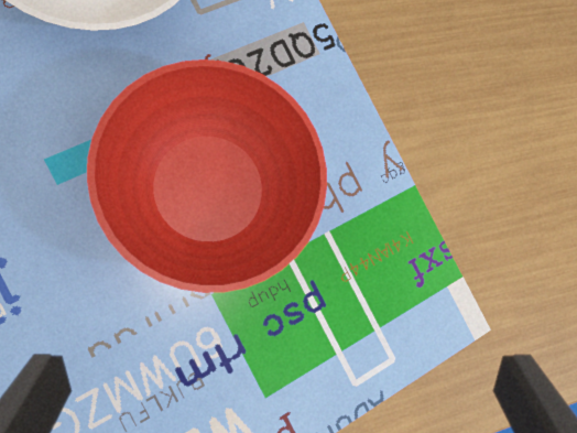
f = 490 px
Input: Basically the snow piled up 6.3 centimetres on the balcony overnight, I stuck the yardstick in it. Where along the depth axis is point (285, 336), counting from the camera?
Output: Around 24.3 centimetres.
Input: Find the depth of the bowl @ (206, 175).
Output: Around 24.1 centimetres.
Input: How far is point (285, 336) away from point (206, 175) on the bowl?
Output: About 9 centimetres, straight-line.
